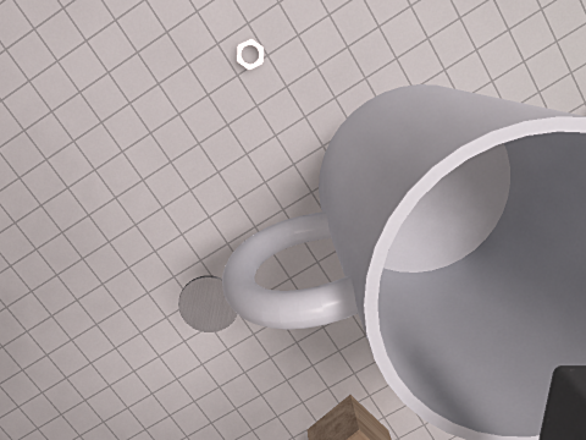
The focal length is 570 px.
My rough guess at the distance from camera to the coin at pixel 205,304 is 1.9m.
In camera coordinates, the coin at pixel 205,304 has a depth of 0.24m.
